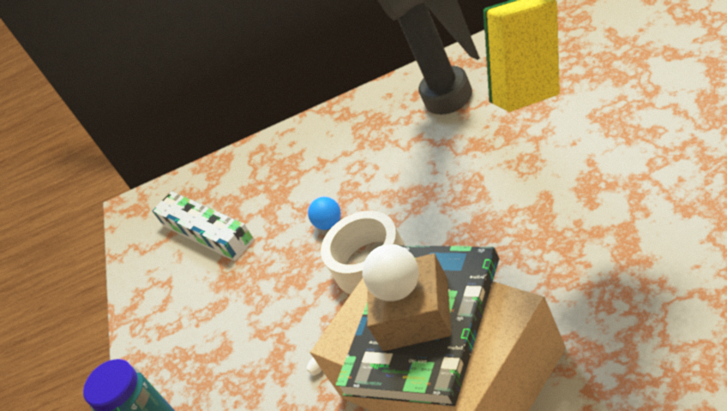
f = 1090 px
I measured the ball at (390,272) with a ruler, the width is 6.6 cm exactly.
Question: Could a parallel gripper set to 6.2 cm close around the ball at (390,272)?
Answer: no

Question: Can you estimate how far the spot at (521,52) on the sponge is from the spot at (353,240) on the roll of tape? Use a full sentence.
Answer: As the crow flies, the spot at (353,240) on the roll of tape to the spot at (521,52) on the sponge is 47.8 cm.

